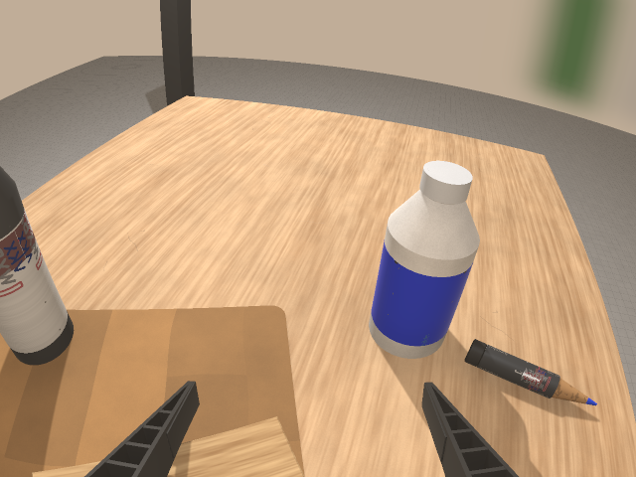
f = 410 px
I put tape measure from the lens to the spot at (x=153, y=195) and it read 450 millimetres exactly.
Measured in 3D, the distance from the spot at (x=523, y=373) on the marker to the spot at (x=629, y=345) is 1519 millimetres.
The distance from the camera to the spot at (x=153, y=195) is 450 millimetres.
